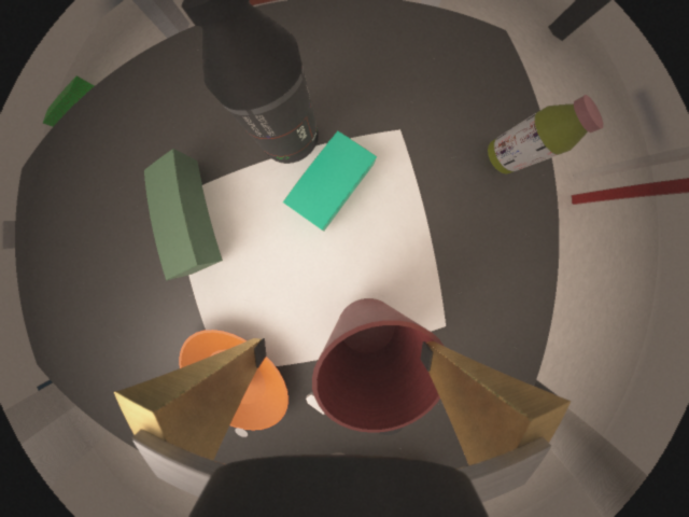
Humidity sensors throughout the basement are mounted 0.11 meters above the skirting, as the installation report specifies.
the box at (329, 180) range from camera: 0.199 meters.
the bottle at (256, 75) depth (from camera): 0.088 meters.
